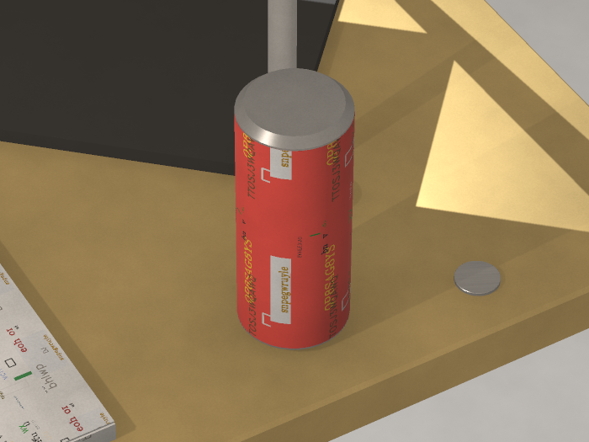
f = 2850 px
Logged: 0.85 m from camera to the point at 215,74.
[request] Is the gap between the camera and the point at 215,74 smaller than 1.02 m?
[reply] Yes
